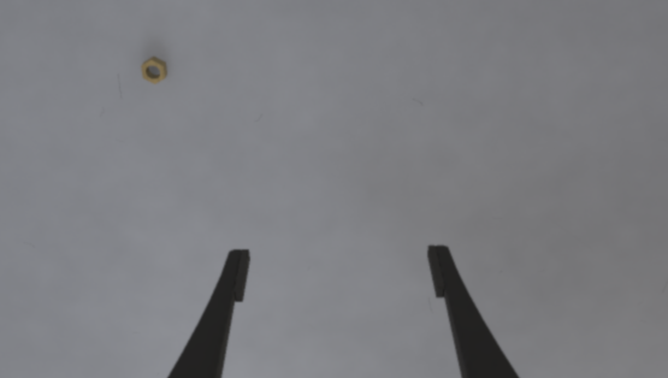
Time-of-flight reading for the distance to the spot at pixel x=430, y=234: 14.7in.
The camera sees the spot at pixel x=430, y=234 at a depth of 14.7in.
